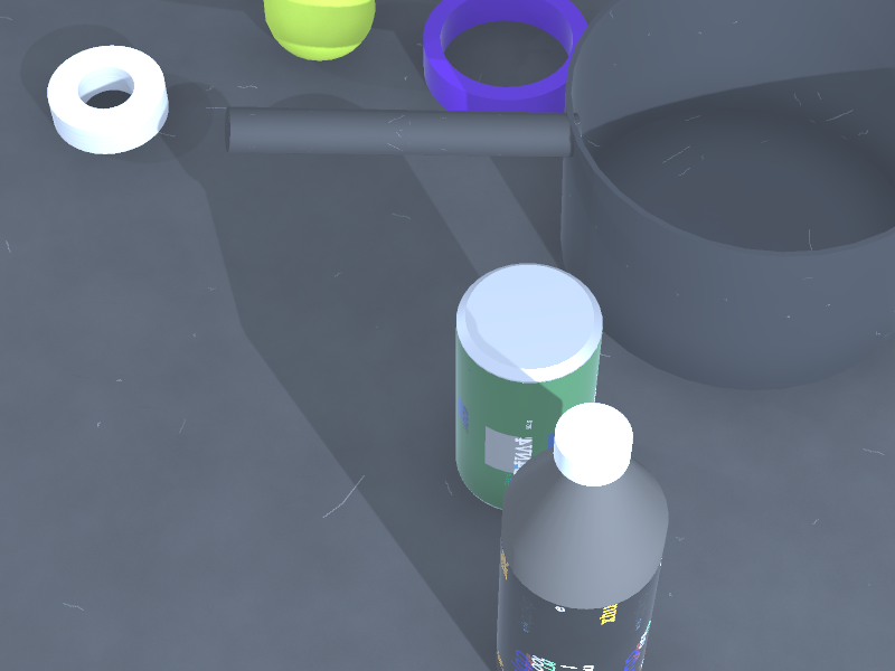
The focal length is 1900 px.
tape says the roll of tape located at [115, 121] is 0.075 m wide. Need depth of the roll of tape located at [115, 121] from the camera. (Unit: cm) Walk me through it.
Actual size ≈ 7.5 cm (given)
Opposite edges: (51, 111), (164, 88)
Apparent size = √((164 - 51)² + (111 - 88)²) = 115 px
Depth = focal length × actual size / apparent size = 1900 × 7.5 / 115 = 123.9 cm
